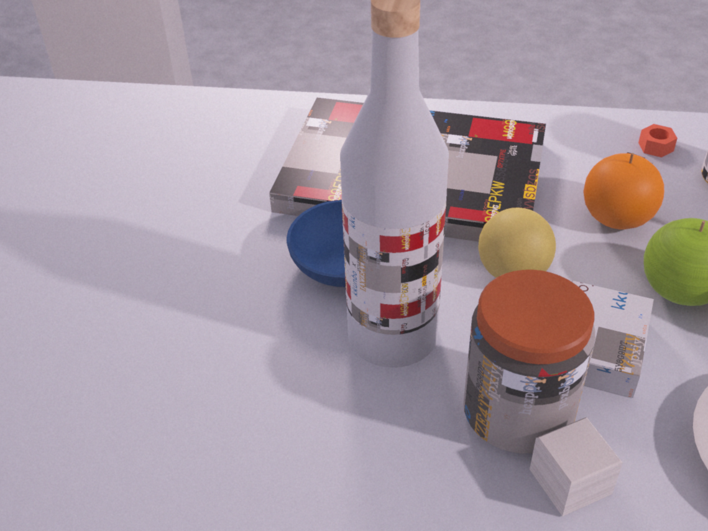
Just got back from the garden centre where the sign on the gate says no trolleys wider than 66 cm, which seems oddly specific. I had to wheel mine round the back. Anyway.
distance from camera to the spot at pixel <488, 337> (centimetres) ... 58.3
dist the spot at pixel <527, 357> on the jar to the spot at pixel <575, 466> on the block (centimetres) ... 8.5
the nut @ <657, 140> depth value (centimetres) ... 89.3
